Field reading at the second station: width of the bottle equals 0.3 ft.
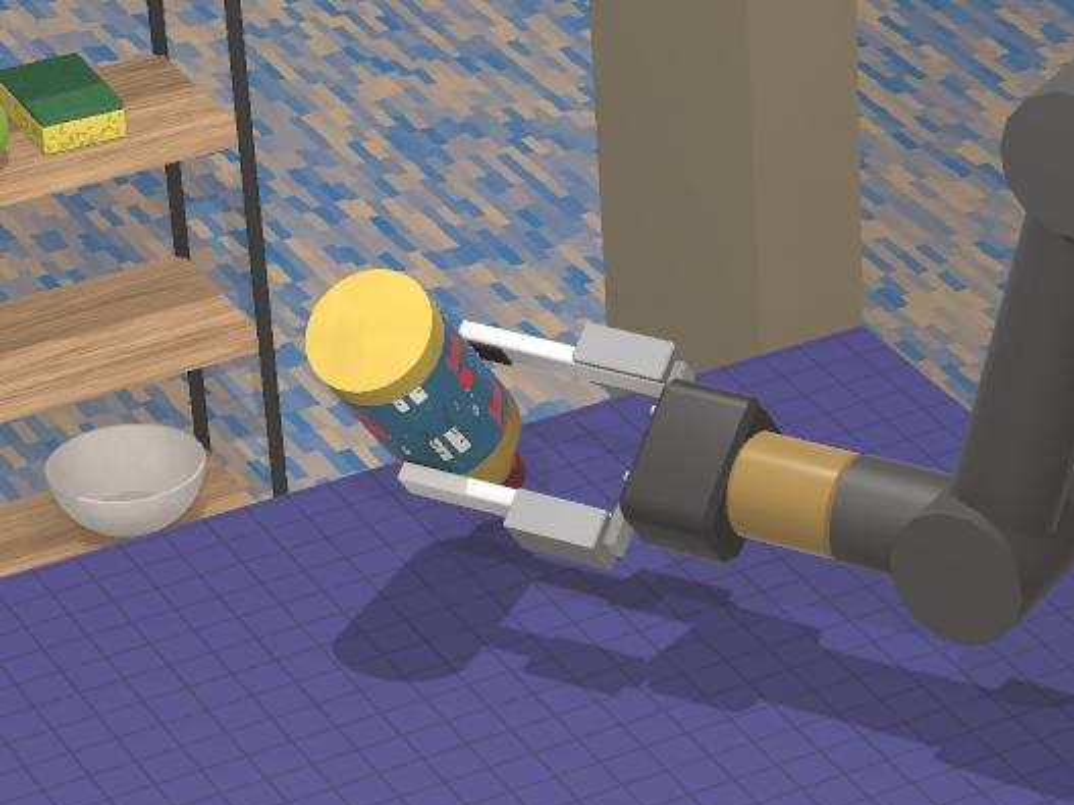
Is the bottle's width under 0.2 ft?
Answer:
no
